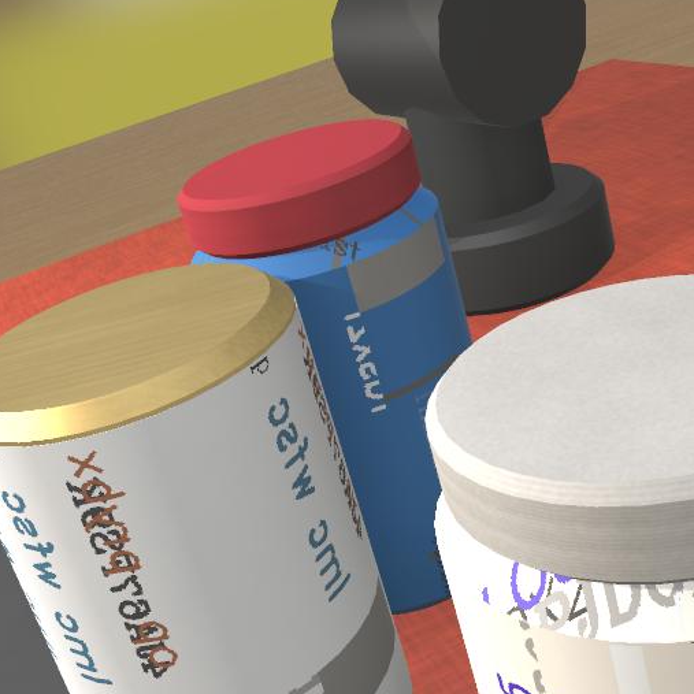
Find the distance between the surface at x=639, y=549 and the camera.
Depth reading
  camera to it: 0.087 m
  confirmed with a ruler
0.087 m.
